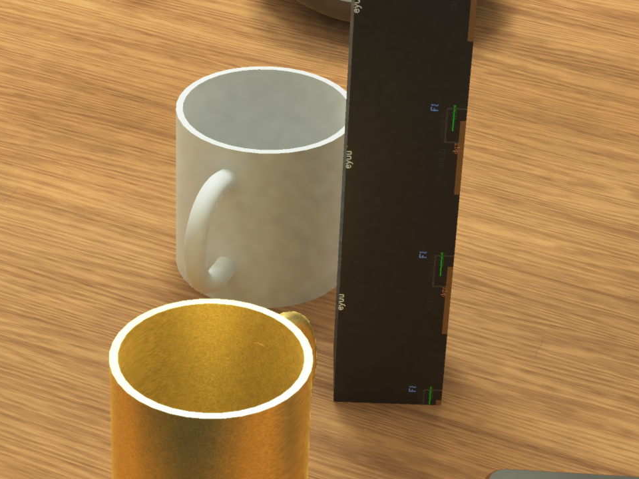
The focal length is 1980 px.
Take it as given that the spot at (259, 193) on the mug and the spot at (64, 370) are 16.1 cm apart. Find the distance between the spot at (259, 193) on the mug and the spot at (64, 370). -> 16.1 cm
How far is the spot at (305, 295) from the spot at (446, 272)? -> 15.9 cm
